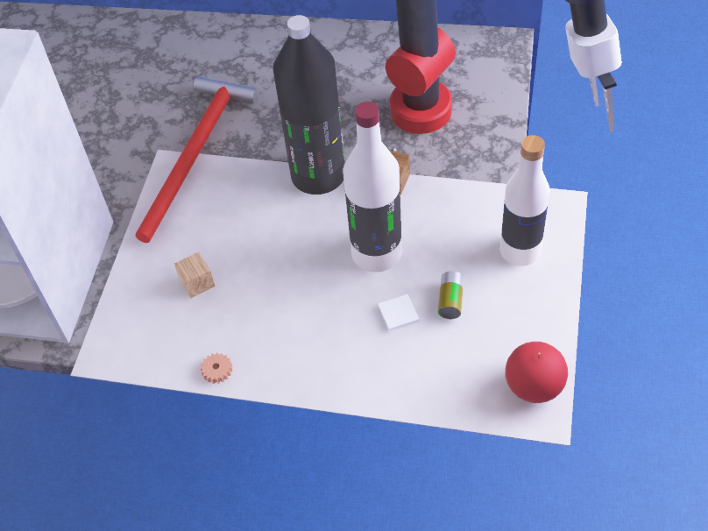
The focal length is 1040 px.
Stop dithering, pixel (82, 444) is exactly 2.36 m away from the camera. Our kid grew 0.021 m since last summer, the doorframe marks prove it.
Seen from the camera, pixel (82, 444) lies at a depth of 2.36 m.
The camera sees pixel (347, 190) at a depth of 1.41 m.
